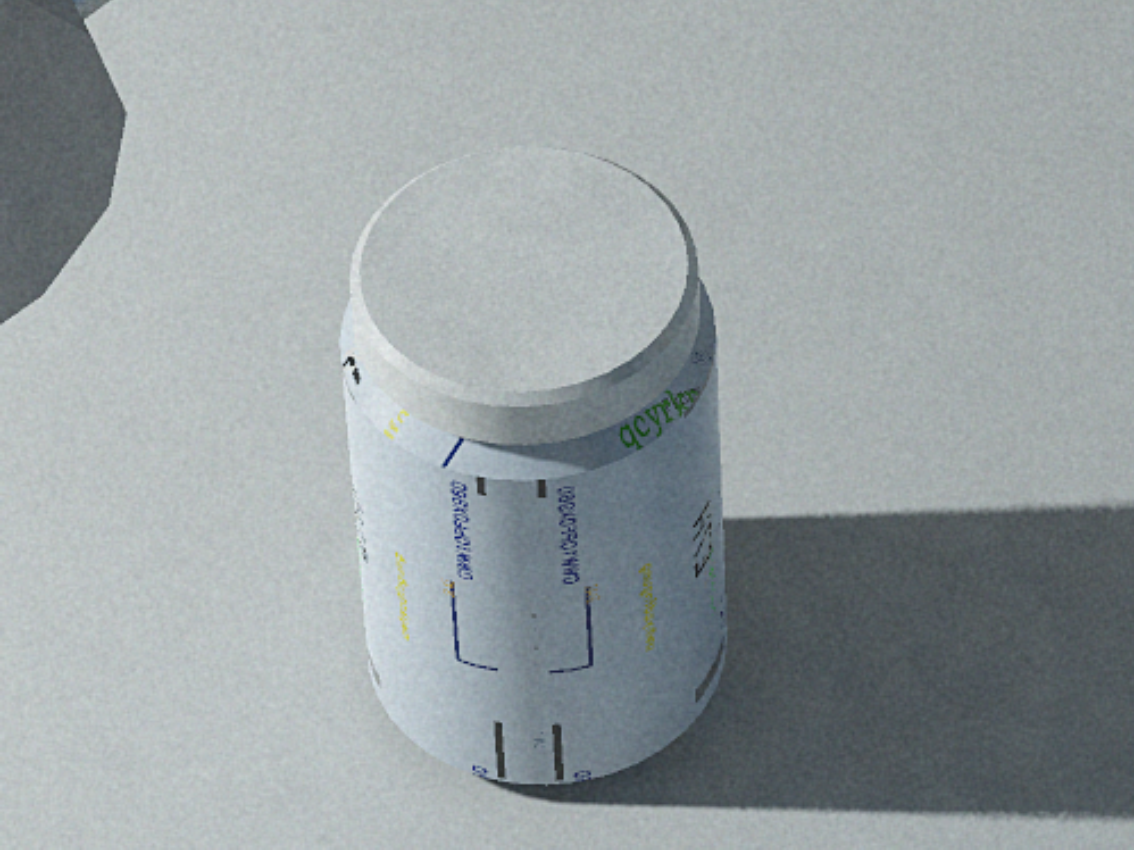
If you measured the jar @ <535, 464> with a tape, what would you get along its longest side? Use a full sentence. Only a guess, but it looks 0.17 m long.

The overall length of the jar @ <535, 464> works out to 0.13 m.

